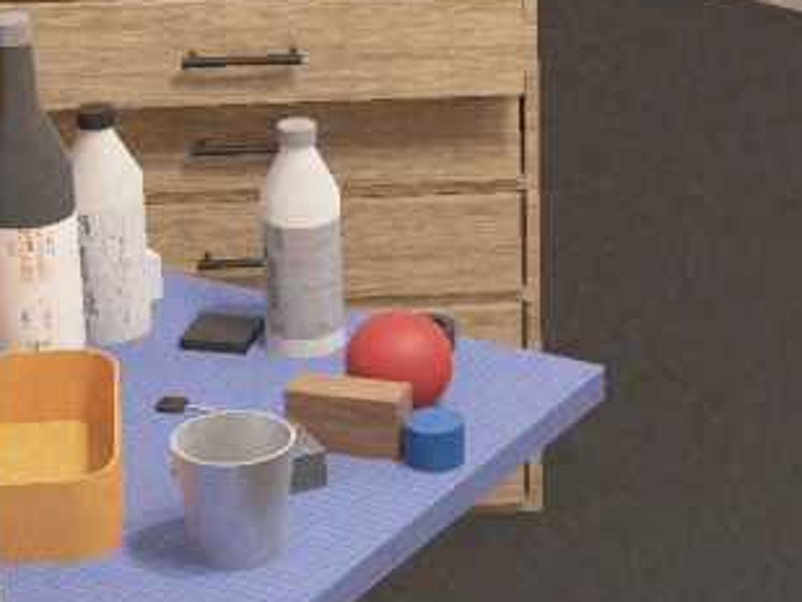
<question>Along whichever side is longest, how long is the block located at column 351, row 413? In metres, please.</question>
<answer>about 0.09 metres</answer>
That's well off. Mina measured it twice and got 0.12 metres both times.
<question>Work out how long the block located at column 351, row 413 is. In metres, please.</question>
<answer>0.12 metres</answer>
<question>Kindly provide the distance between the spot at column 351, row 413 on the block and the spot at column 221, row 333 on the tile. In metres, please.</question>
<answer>about 0.31 metres</answer>
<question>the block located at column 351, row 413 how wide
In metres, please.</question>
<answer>about 0.07 metres</answer>
